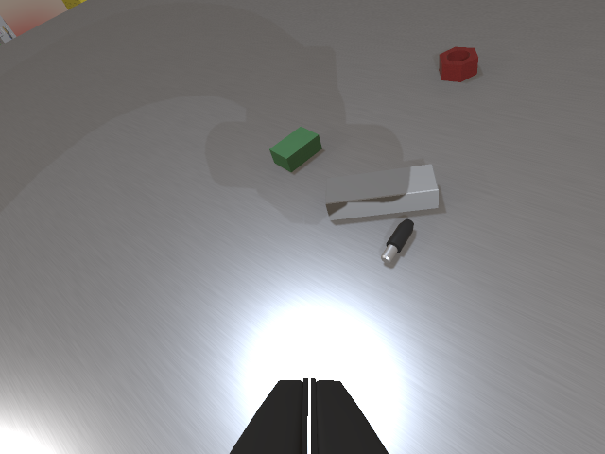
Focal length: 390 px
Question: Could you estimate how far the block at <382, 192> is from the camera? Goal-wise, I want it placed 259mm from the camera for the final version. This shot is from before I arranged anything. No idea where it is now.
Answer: around 330mm

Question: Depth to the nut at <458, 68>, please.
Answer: around 435mm

